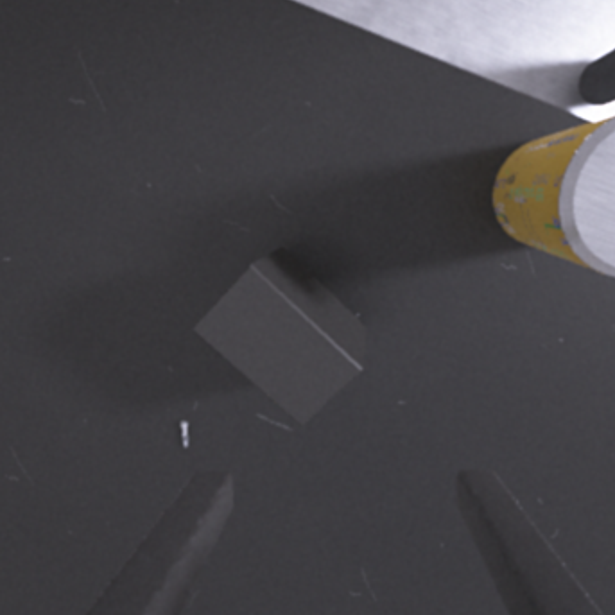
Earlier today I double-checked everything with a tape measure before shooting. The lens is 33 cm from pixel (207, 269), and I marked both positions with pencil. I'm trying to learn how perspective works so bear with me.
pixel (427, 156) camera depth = 28.7 cm
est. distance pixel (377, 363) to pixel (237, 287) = 12.9 cm
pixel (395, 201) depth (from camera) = 29.7 cm
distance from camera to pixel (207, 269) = 33 cm
